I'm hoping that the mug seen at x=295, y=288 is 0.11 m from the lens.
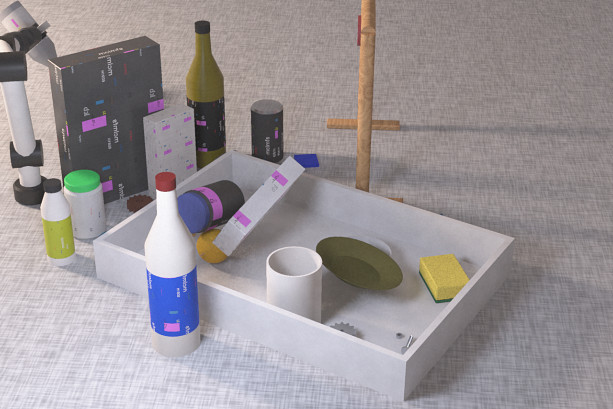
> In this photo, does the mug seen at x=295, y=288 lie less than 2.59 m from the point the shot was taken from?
yes
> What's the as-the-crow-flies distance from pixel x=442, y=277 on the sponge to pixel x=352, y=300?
0.16 m
